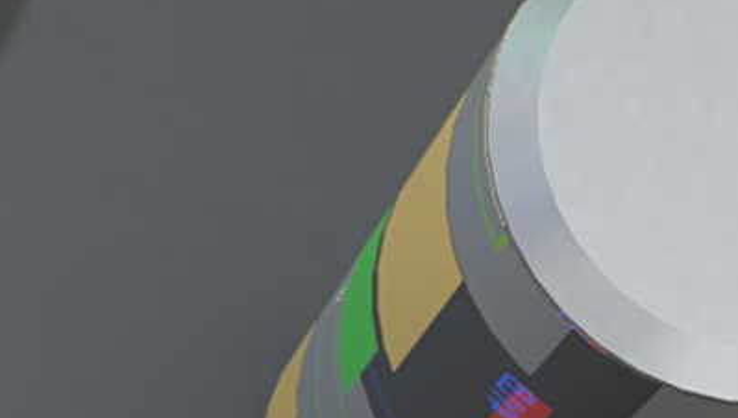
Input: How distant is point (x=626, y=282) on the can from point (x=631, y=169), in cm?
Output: 1
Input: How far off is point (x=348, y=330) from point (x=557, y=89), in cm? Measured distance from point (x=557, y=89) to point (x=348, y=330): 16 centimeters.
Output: 16
